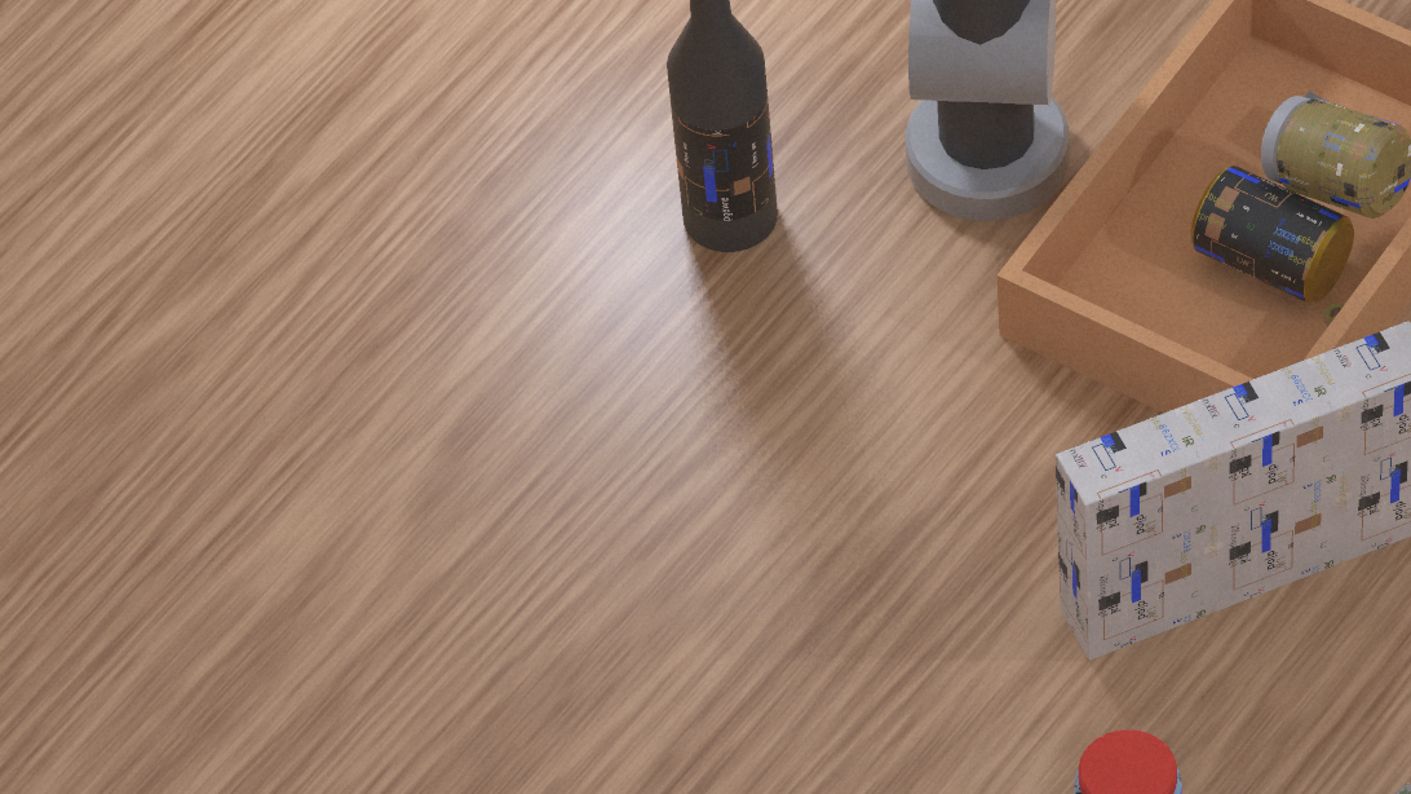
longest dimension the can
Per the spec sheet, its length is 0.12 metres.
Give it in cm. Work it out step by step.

Physical size = 12.0 cm (from the question)
So the length is 12.0 cm.
